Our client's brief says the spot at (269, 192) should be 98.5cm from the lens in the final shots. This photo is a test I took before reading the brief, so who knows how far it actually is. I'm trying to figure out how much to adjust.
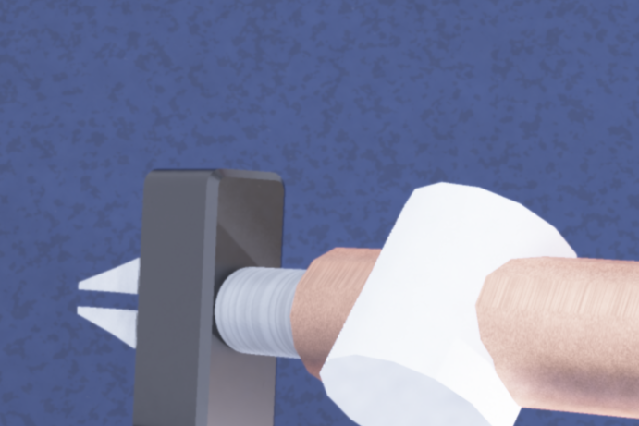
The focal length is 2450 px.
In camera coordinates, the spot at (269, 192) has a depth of 114.8cm.
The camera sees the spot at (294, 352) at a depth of 109.3cm.
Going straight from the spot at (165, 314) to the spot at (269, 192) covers 7.6cm.
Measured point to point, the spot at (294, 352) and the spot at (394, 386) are 10.6cm apart.
